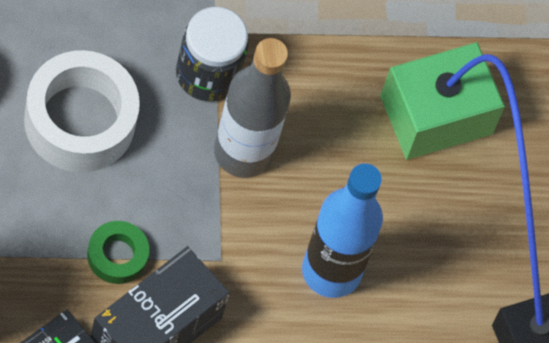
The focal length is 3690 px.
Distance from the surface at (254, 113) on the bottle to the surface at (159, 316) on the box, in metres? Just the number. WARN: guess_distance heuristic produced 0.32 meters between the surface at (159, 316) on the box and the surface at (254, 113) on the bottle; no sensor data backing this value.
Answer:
0.21
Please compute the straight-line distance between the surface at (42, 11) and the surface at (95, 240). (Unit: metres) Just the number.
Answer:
0.26
